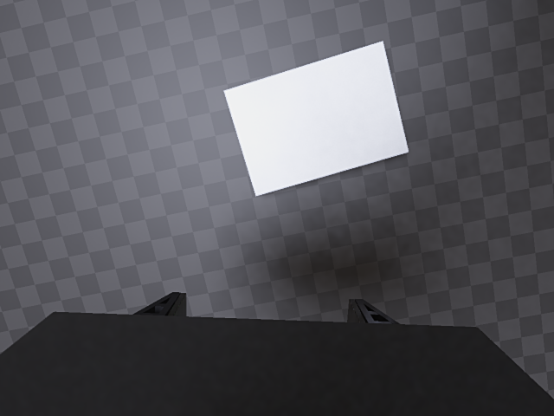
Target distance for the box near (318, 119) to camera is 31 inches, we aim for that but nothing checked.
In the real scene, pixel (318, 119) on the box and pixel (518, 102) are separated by 6 inches, point to point.
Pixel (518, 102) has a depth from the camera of 10 inches.
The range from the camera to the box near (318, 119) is 10 inches.
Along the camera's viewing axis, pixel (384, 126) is 10 inches out.
